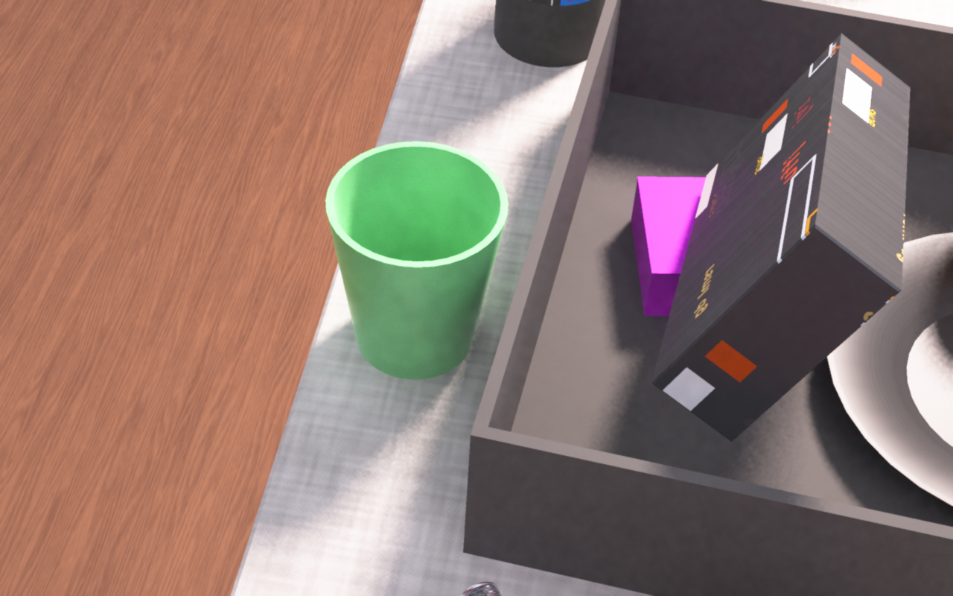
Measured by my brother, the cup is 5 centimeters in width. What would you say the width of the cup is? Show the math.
Real size ≈ 5.0 cm, as given
There's nothing to calculate: the width is 5.0 cm.
